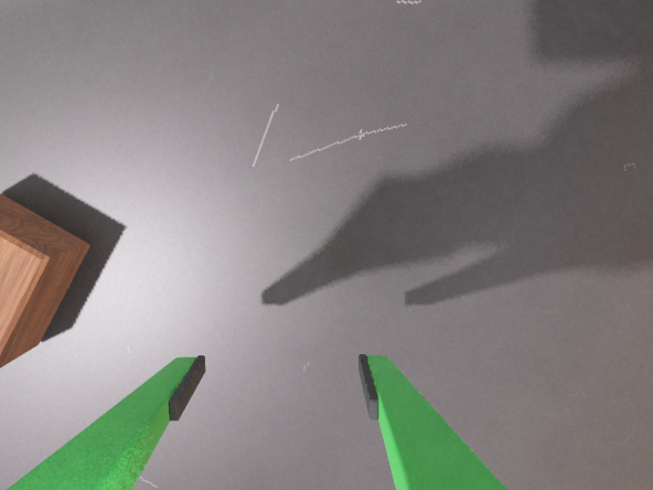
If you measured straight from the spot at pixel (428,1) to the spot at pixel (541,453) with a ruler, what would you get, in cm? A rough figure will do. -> 19
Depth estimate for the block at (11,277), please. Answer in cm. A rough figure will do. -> 14
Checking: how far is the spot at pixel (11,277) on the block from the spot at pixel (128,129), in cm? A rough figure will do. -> 7
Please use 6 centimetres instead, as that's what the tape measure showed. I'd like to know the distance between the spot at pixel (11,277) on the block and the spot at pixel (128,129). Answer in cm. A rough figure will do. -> 6
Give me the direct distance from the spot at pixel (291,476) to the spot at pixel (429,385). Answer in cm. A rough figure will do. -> 6
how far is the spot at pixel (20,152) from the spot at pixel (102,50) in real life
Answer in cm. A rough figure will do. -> 5
